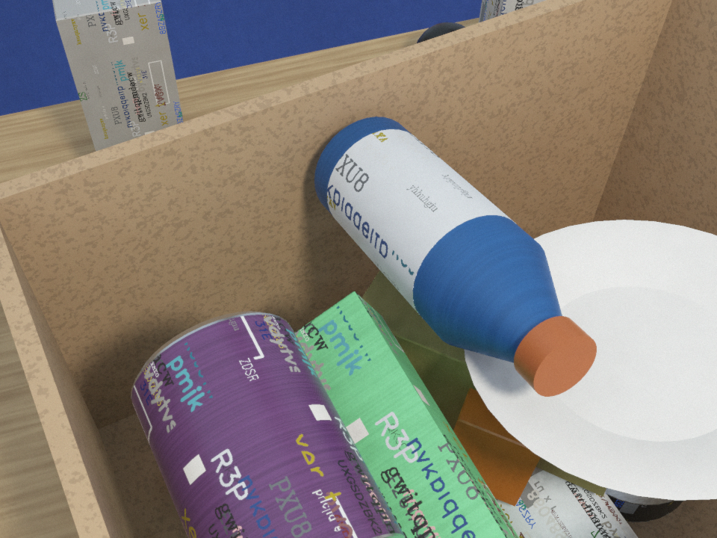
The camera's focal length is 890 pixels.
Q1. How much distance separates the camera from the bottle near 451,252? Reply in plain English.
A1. Approximately 36.7 cm.

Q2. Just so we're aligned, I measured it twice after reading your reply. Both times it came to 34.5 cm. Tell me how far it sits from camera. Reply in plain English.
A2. 34.5 cm, as you mentioned.

